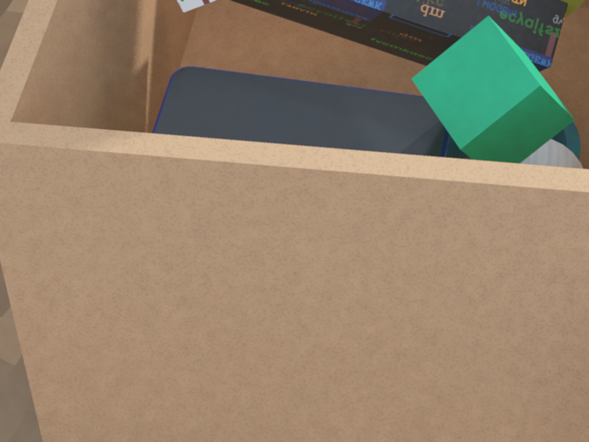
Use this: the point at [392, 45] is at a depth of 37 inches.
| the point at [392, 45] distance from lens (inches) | 37 |
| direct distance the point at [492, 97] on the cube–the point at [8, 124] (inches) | 8.5 |
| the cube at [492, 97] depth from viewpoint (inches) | 29.4 |
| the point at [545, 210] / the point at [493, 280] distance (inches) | 2 |
